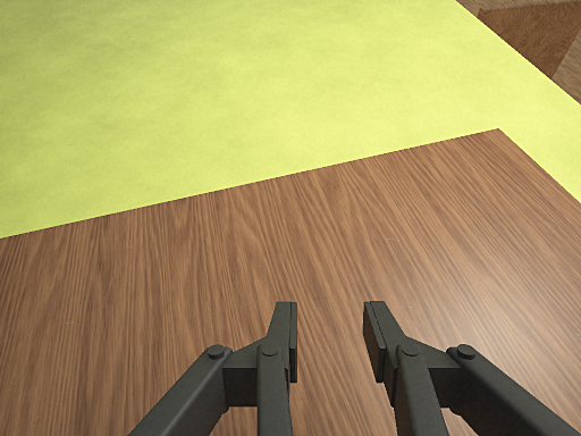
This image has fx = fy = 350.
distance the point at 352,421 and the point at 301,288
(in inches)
2.7 in.
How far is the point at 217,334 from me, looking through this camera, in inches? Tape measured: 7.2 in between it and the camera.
7.2 in.
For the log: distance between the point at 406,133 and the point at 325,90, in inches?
3.6 in.
